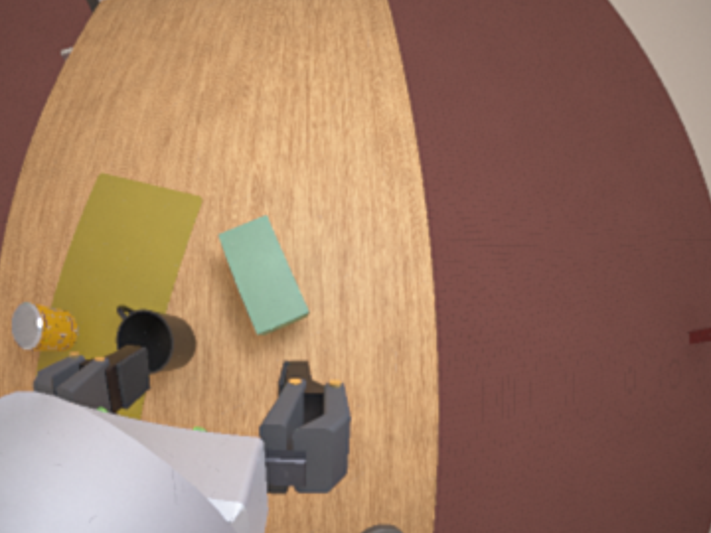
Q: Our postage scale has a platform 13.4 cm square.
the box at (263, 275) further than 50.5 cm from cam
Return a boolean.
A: false
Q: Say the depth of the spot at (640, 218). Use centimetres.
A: 193.3
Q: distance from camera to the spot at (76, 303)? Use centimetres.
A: 46.3
